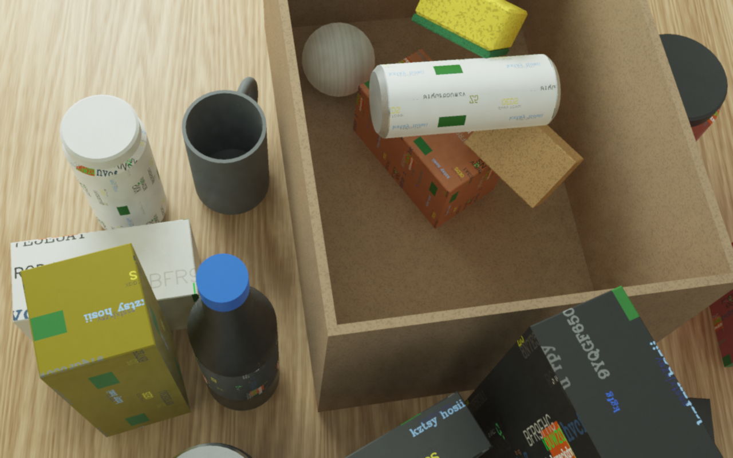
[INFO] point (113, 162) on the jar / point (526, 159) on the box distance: 31 cm
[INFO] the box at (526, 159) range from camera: 68 cm
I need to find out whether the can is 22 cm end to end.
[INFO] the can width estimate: 5 cm
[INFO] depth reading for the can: 62 cm
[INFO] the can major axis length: 14 cm
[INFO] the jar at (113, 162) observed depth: 63 cm
